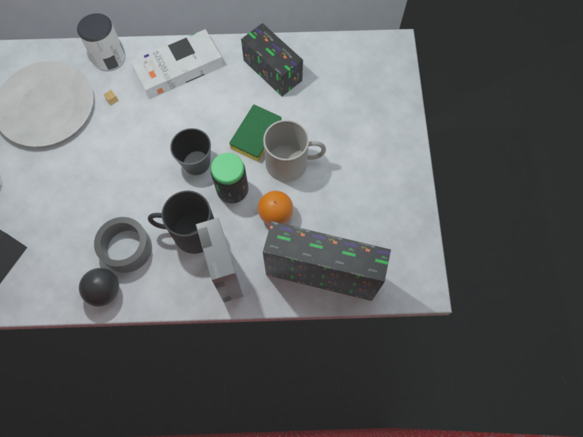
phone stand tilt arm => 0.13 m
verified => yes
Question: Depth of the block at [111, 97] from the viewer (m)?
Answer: 1.211 metres.

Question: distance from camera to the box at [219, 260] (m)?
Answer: 0.917 metres.

